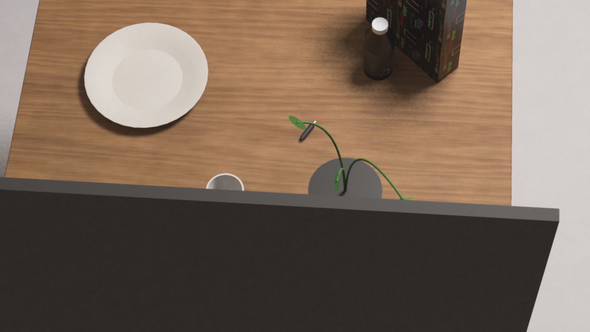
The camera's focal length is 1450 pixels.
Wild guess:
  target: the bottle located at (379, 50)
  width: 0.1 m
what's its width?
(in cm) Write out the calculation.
Depth: about 272.5 cm
Edge pixels: (363, 48), (394, 49)
Apparent size = sqrt((394 - 363)^2 + (49 - 48)^2) = 31 px
Real size = depth * apparent size / focal length = 272.5 * 31 / 1450 = 5.8 cm
